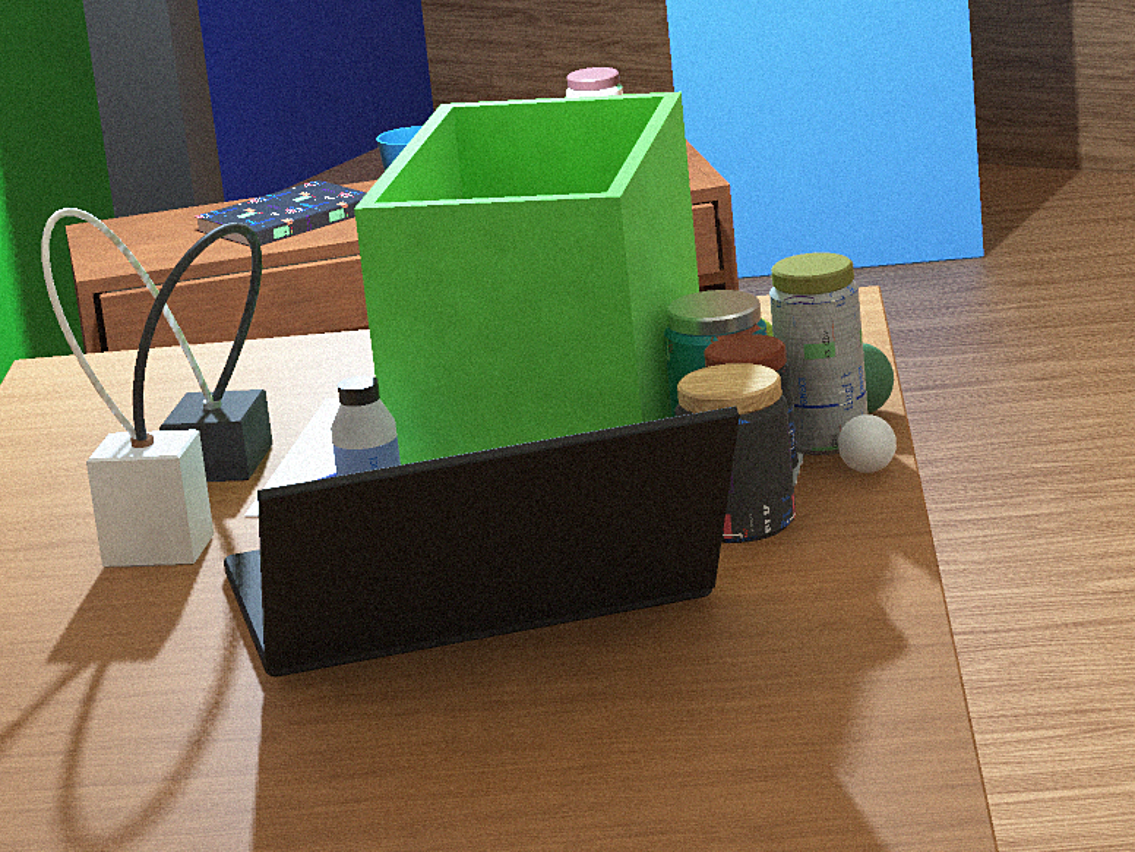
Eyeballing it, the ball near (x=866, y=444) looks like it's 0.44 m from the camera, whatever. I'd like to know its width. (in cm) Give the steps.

Depth ≈ 244.9 cm
Opposite edges: (838, 443), (895, 443)
Size in the image = 895 − 838 = 57 px
Focal length ≈ 3340 px
Real size = depth × size in the image ÷ focal length = 244.9 × 57 ÷ 3340 = 4.2 cm
